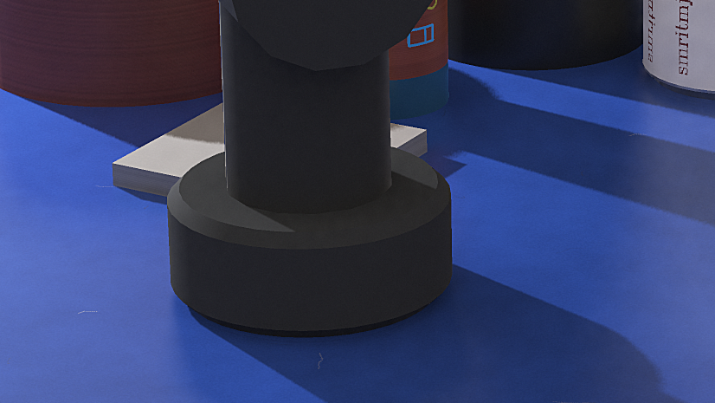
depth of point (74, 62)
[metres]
1.303 m
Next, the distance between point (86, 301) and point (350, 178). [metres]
0.097 m
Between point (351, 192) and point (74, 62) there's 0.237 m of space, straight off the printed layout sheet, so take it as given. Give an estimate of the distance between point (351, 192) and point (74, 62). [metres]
0.237 m
